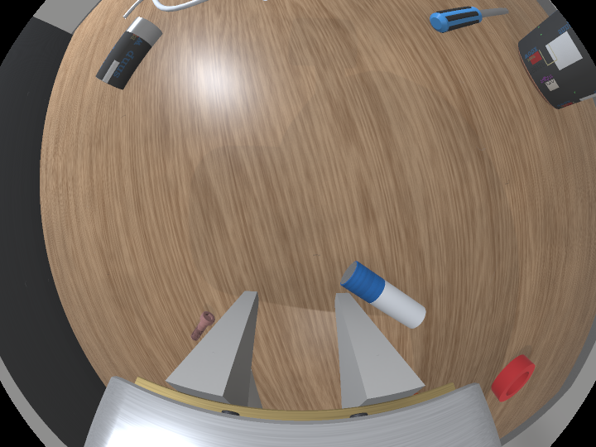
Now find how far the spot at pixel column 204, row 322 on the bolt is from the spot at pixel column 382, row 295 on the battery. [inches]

approximately 4.1 inches

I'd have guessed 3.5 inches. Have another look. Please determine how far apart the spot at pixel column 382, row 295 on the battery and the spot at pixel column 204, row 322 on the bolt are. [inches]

approximately 4.1 inches

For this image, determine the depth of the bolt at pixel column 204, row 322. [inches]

approximately 4.4 inches

